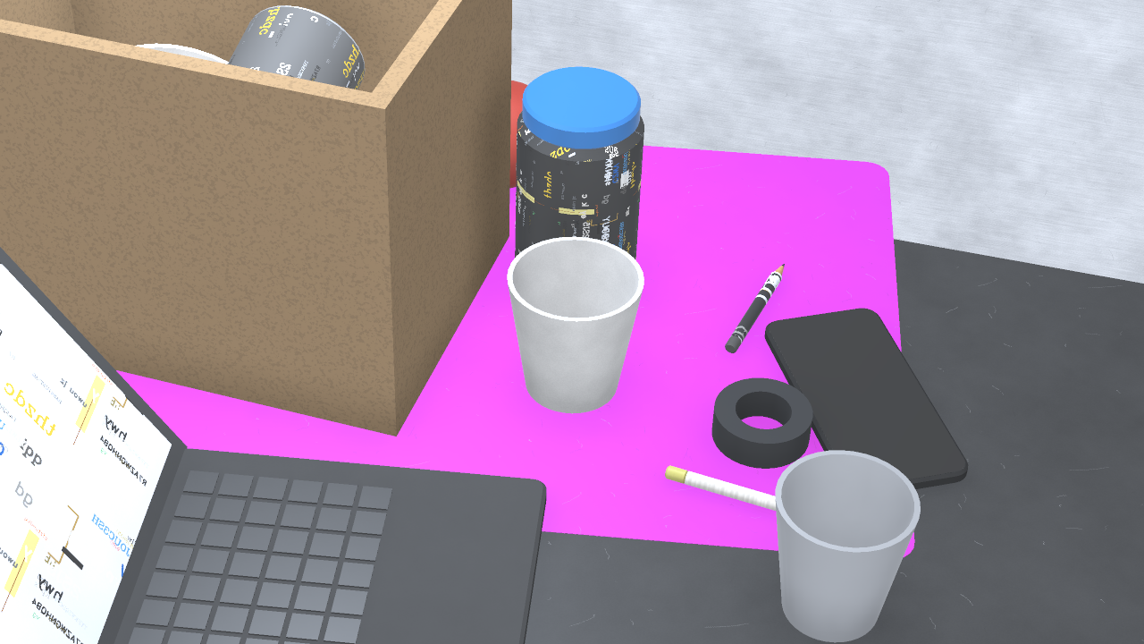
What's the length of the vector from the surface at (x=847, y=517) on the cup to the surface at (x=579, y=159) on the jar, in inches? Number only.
10.3

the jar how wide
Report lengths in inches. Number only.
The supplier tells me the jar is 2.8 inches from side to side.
2.8

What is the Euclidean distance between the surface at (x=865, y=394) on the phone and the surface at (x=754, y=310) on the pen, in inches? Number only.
3.7

